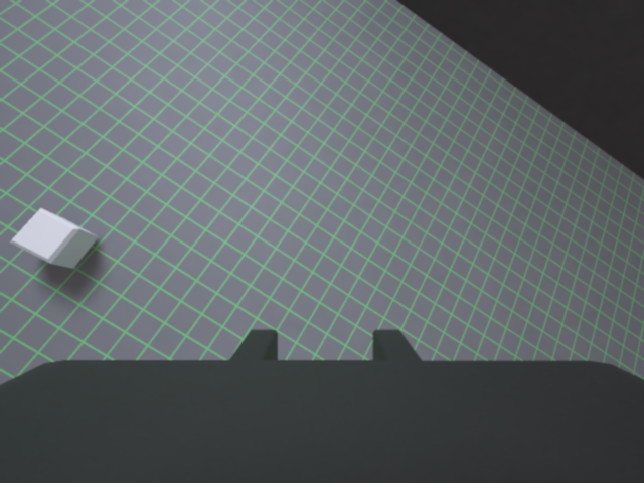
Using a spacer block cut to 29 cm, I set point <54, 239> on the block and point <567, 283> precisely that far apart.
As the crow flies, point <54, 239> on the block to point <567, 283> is 29 cm.
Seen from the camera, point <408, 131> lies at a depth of 19.5 cm.
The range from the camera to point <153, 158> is 15.5 cm.
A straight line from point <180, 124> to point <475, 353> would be 21.6 cm long.
